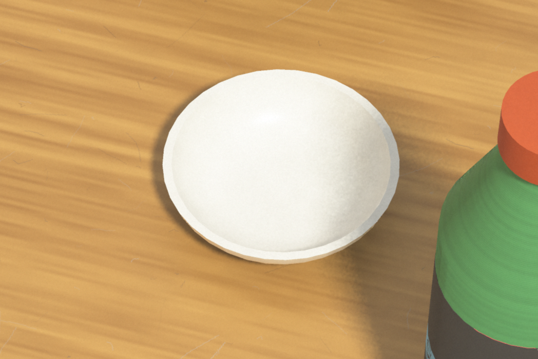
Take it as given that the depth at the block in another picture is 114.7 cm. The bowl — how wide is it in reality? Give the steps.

Distance: about 86.7 cm
Opposite edges: (162, 166), (399, 166)
Span in pixels = 399 - 162 = 237 px
Focal length: about 2580 px
Real span = distance * span in pixels / focal length = 86.7 * 237 / 2580 = 8.0 cm
